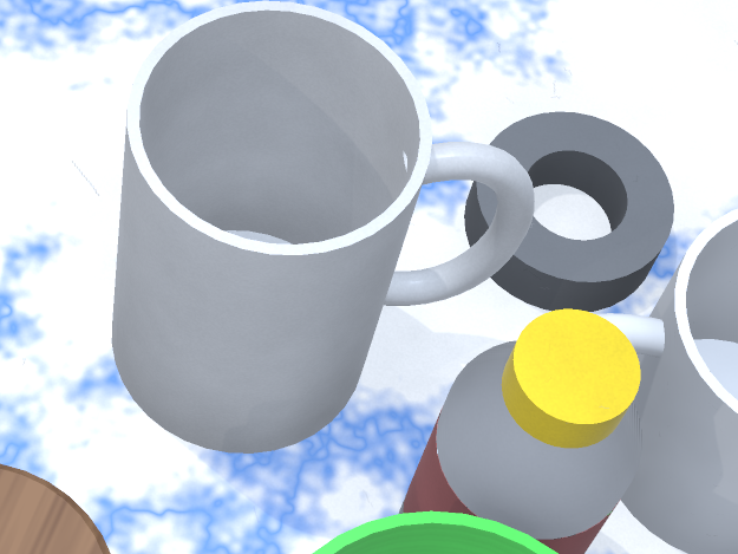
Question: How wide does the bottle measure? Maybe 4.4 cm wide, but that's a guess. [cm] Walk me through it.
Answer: Distance: about 46.5 cm
Edges: (449, 393), (635, 471)
Apparent size = sqrt((635 - 449)^2 + (471 - 393)^2) = 202 px
Focal length: about 1900 px
True size = distance * apparent size / focal length = 46.5 * 202 / 1900 = 4.9 cm
